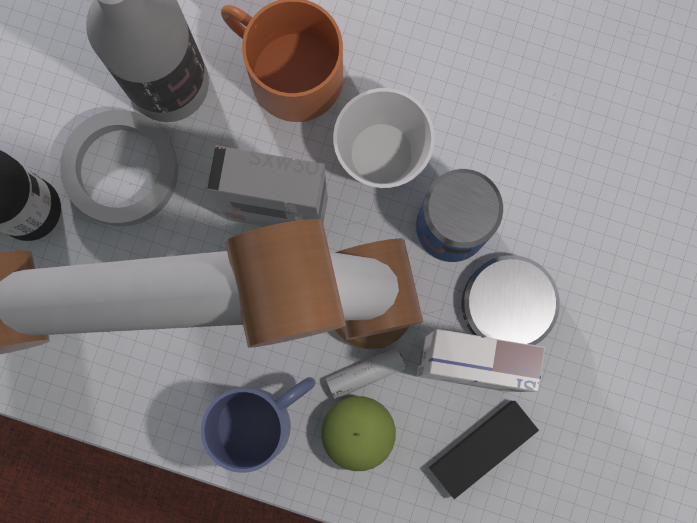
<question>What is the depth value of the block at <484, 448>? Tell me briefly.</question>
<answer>Roughly 110.9 centimeters from the viewpoint.</answer>
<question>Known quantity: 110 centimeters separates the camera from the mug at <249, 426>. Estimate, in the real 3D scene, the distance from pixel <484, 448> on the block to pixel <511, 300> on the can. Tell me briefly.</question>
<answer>It comes to 12.8 centimeters.</answer>
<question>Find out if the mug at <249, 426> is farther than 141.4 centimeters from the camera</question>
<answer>No</answer>
